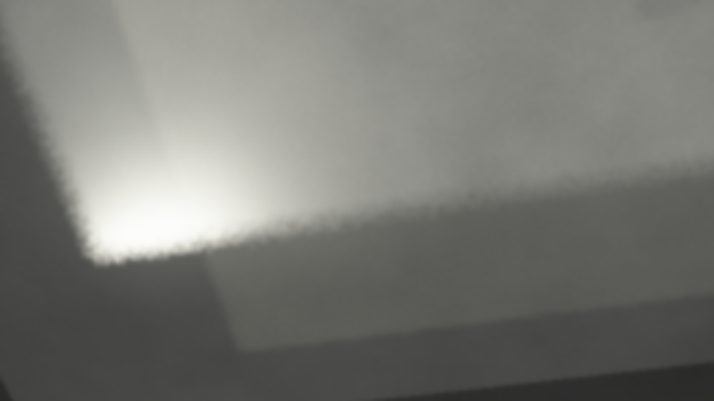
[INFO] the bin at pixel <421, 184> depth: 0.21 m
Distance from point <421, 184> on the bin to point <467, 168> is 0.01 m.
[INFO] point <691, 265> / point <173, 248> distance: 0.11 m
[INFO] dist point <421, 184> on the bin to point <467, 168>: 0.01 m
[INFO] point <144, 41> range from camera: 0.18 m
